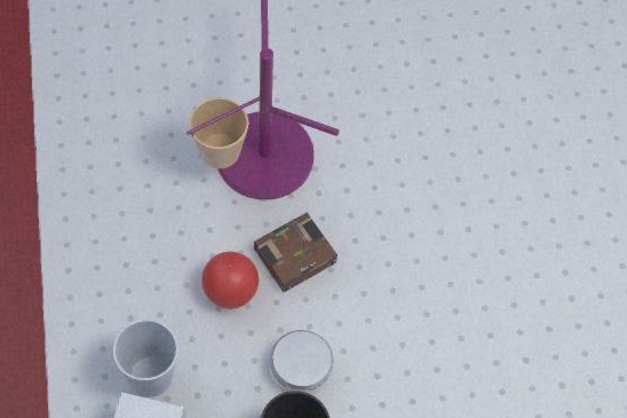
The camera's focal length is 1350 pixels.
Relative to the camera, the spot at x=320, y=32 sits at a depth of 2.1 meters.
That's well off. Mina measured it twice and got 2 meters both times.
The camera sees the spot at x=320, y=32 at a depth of 2 meters.
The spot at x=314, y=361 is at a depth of 1.7 meters.
